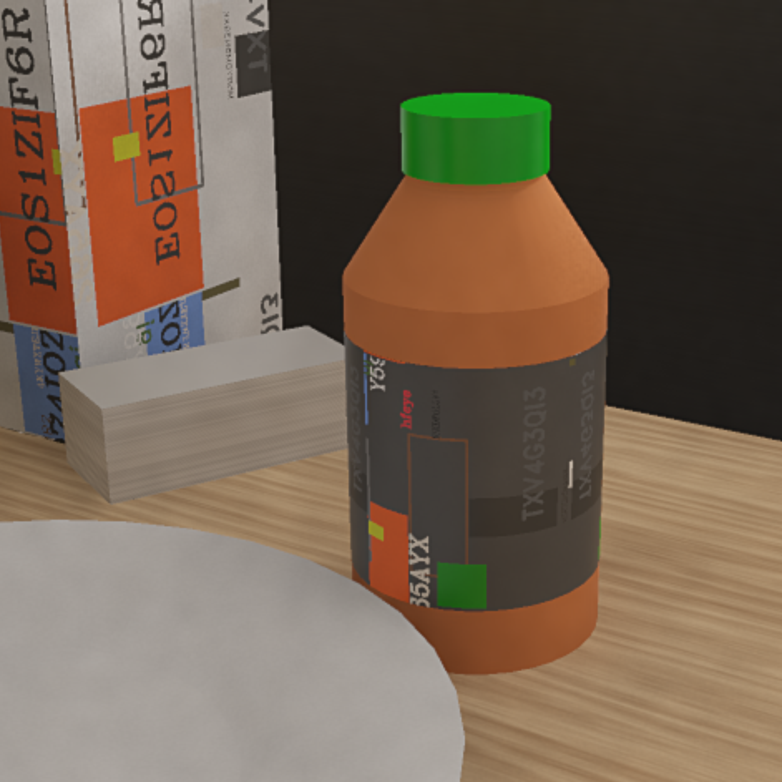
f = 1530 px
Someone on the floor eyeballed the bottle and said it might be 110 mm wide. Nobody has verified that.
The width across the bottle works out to 53 mm.
